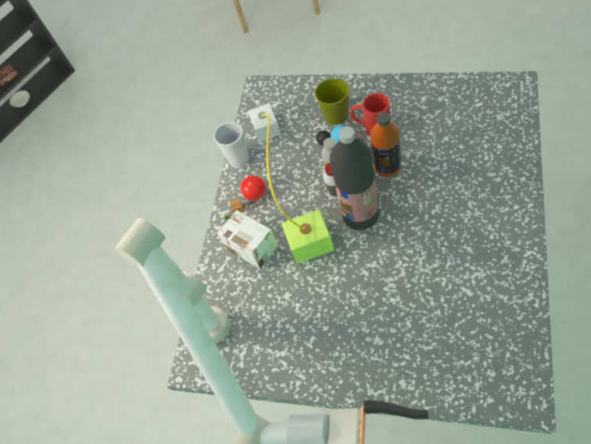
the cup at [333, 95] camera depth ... 160.6 cm
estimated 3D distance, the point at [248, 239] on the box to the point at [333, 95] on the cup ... 48.1 cm
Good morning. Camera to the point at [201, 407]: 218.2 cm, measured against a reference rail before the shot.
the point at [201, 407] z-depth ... 218.2 cm
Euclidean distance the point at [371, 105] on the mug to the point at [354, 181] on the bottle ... 35.9 cm
